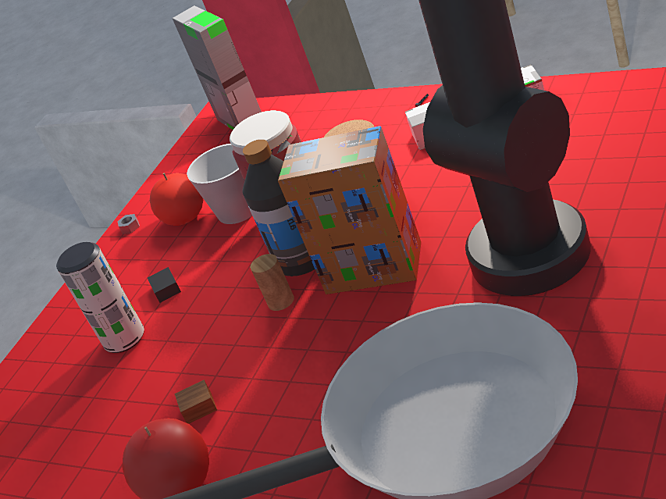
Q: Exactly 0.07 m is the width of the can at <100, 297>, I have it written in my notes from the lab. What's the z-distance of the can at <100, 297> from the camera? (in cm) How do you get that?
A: Physical size ≈ 7.0 cm (from the question)
Edges: (81, 309), (120, 285)
Size in the image = sqrt((120 - 81)^2 + (309 - 285)^2) = 46 px
Focal length ≈ 1110 px
Distance = focal length * physical size / size in the image = 1110 * 7.0 / 46 = 168.9 cm
